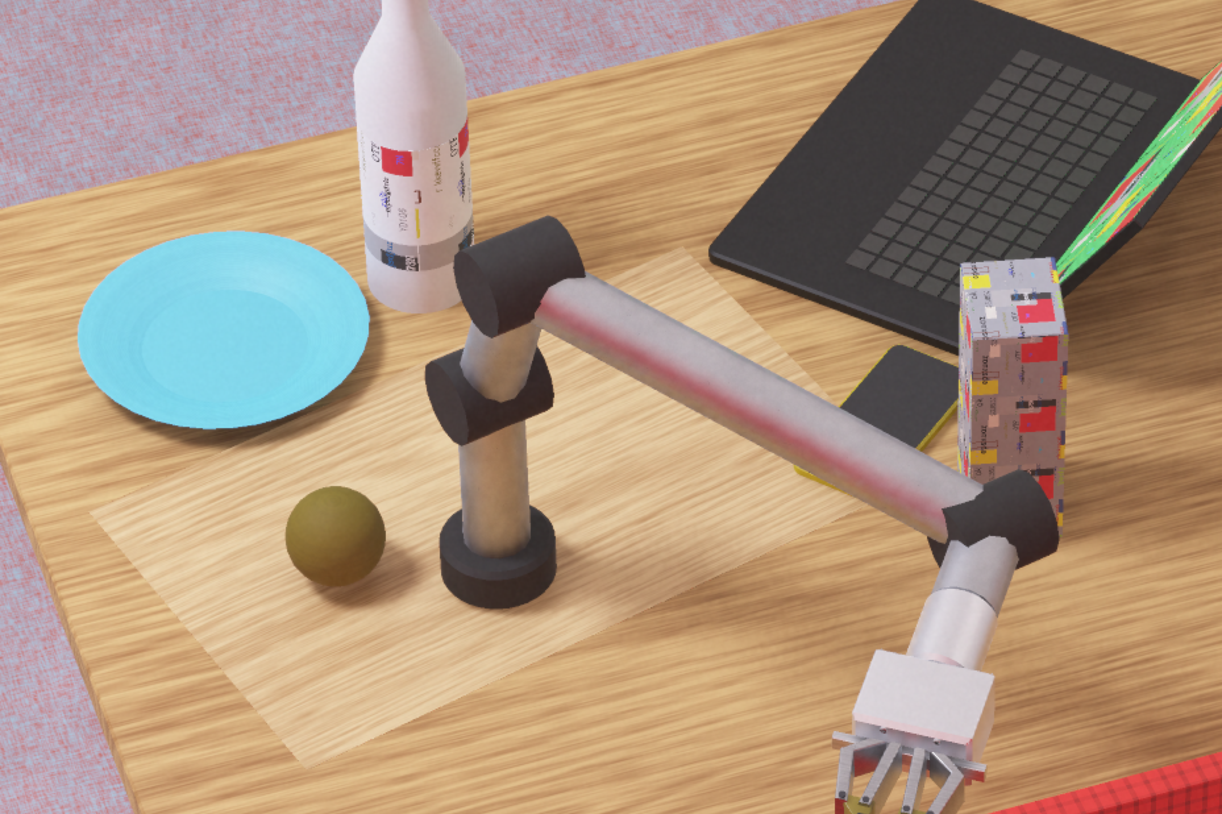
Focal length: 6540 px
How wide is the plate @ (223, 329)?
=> ~0.7 ft.
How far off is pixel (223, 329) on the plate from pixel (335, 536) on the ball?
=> ~0.9 ft.
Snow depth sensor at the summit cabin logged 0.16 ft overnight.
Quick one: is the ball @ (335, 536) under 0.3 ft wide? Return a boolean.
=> True
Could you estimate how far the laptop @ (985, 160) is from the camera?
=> ~15.2 ft.
